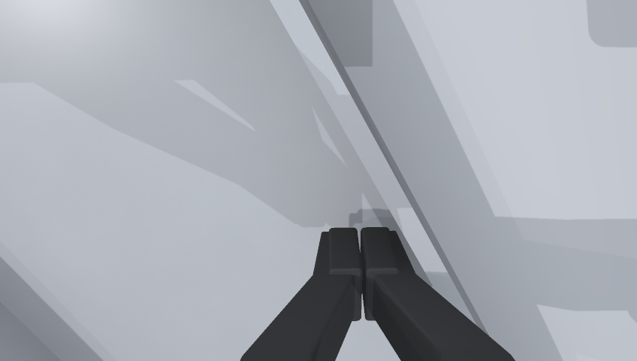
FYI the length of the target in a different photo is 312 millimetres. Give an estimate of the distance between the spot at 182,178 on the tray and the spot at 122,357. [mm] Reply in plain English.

A string stretched from the spot at 182,178 on the tray to the spot at 122,357 would measure 78 millimetres.

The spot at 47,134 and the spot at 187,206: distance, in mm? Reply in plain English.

The 3D distance between the spot at 47,134 and the spot at 187,206 comes to 45 millimetres.

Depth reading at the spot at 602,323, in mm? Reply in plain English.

The z-distance from the camera to the spot at 602,323 is 157 millimetres.

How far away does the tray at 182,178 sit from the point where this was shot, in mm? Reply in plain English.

Along the camera's viewing axis, the tray at 182,178 is 135 millimetres out.

